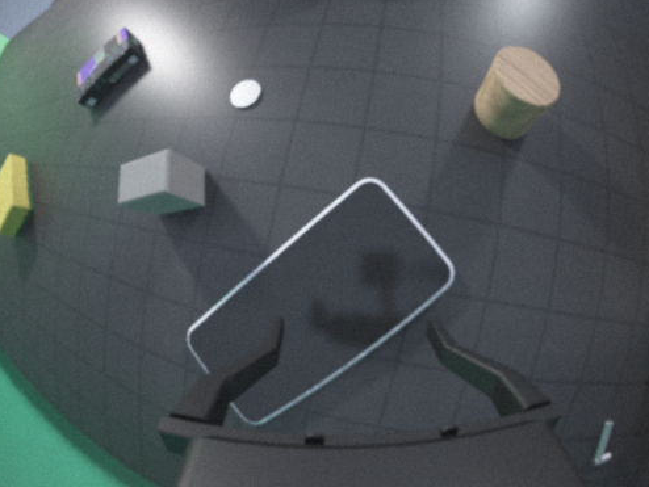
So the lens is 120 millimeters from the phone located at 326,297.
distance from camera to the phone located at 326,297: 120 millimeters
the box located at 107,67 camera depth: 150 millimeters
